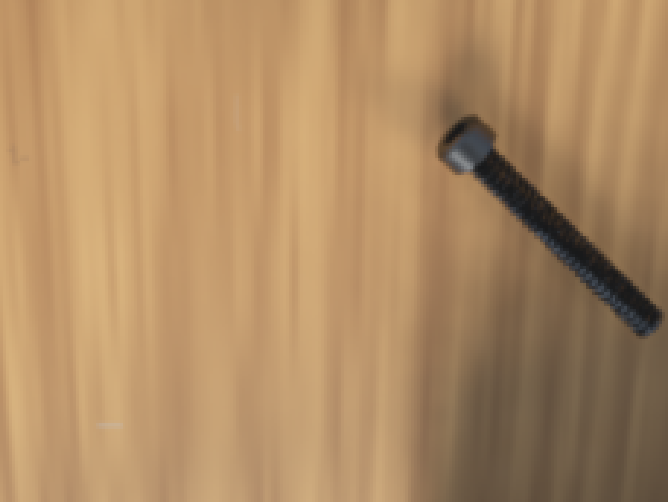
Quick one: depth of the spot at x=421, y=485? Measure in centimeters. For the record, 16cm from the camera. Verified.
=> 16
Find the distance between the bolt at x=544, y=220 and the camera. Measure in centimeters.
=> 14.5
